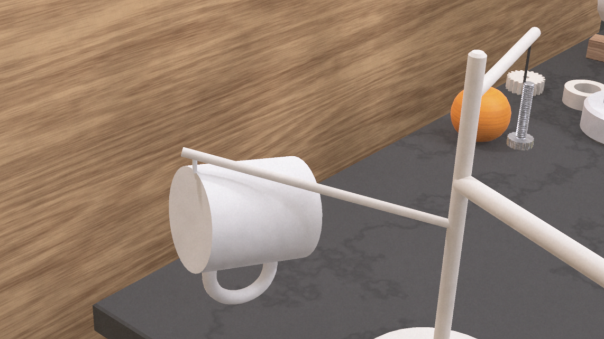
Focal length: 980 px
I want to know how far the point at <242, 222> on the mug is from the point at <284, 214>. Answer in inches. 1.2
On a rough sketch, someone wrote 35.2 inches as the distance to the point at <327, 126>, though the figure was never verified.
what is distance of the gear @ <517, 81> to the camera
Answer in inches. 47.4
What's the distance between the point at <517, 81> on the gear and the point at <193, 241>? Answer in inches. 26.5
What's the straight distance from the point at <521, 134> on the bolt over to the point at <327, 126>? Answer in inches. 23.4
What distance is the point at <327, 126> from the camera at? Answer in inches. 51
